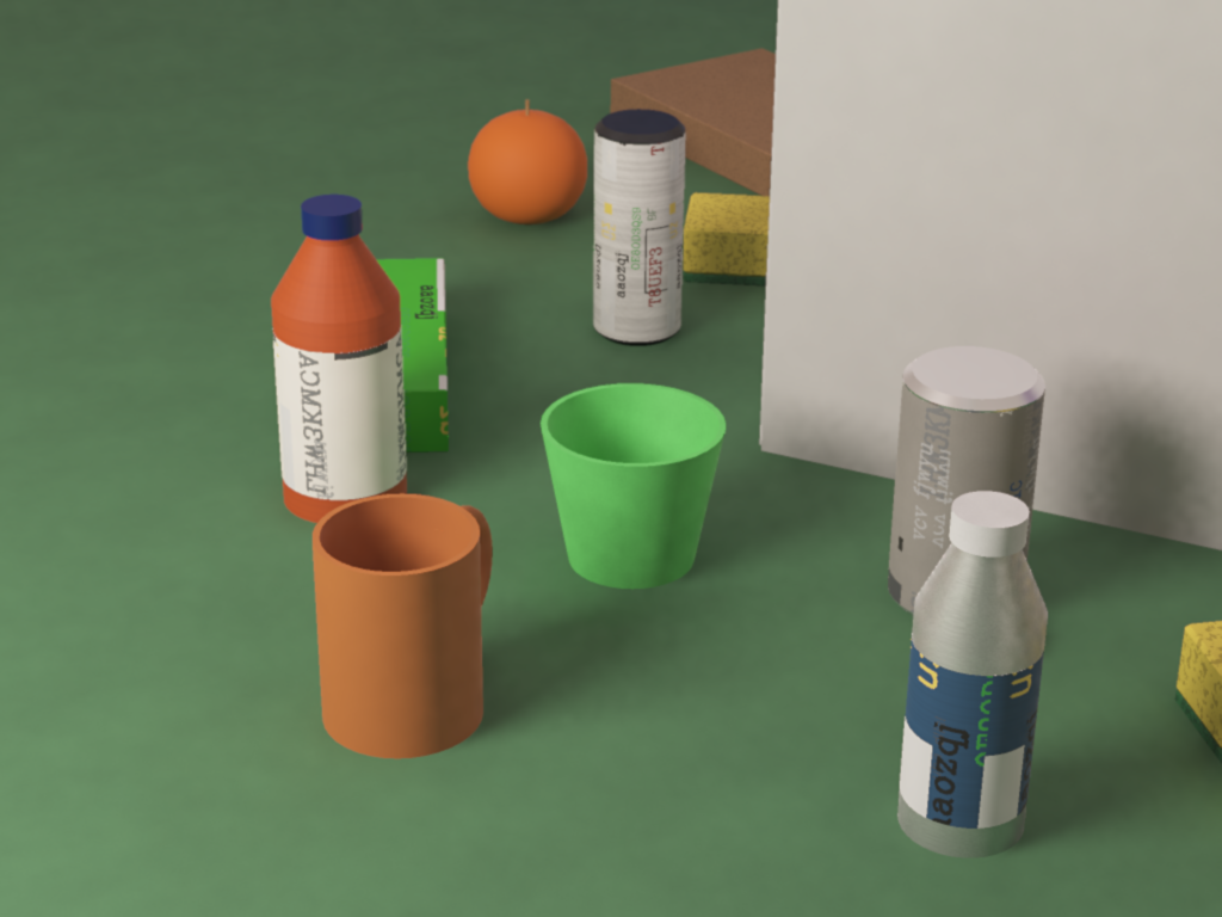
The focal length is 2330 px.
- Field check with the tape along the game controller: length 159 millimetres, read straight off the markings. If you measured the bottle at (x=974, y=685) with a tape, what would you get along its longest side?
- roughly 154 millimetres
